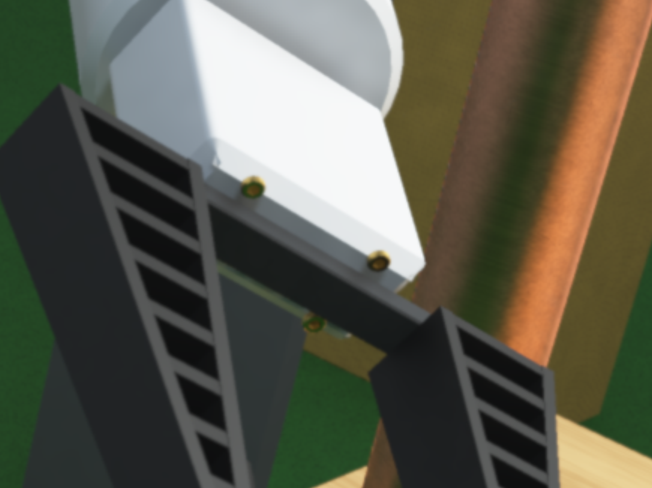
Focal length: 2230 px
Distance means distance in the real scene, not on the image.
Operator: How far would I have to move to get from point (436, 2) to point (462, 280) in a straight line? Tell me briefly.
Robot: The distance is about 121.7 inches.
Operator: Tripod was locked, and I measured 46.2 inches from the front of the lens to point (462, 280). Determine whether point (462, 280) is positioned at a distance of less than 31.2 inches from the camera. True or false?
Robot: false
